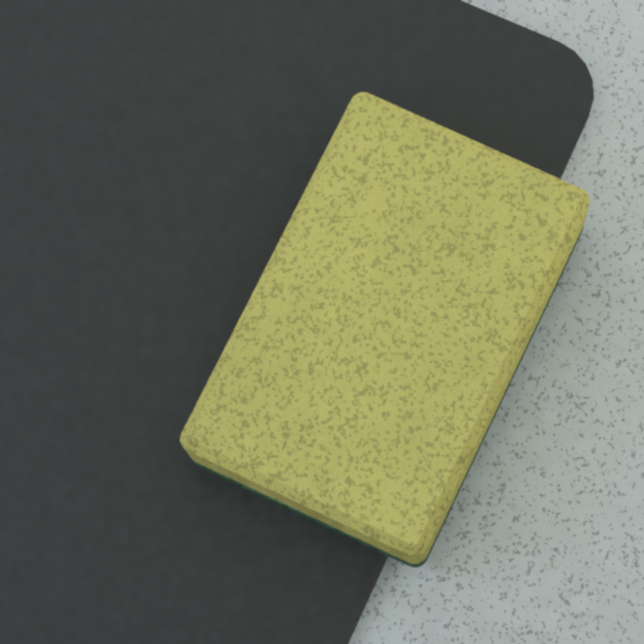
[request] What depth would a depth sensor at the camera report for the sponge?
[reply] It's roughly 40.3 centimeters from the lens.
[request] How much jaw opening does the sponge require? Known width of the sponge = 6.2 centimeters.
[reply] The stated value is 6.2 centimeters.
